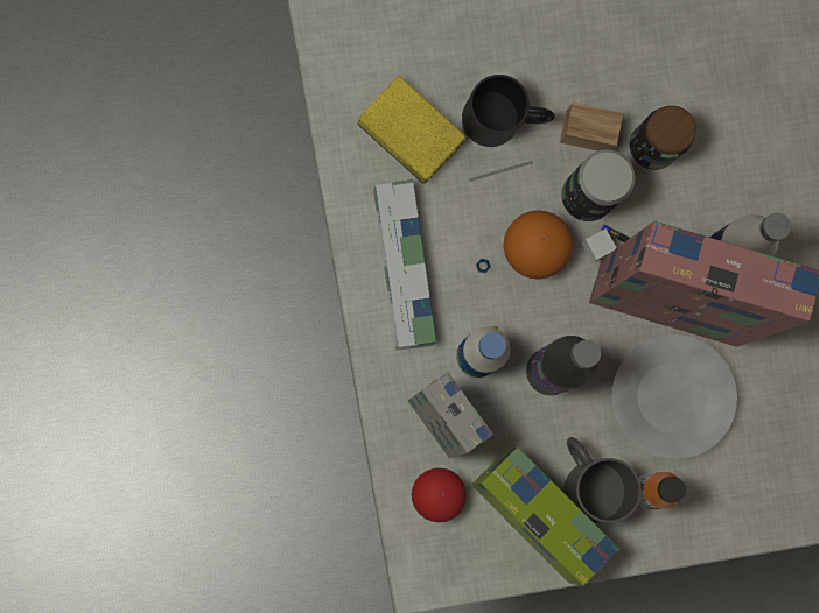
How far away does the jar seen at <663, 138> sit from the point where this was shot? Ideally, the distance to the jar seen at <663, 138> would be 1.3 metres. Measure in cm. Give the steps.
Physical span ≈ 6.0 cm
Edge pixels: (645, 119), (680, 155)
Span in the image = √((680 - 645)² + (155 - 119)²) = 50 px
Focal length ≈ 1730 px
Depth = focal length × physical span / span in the image = 1730 × 6.0 / 50 = 207.6 cm
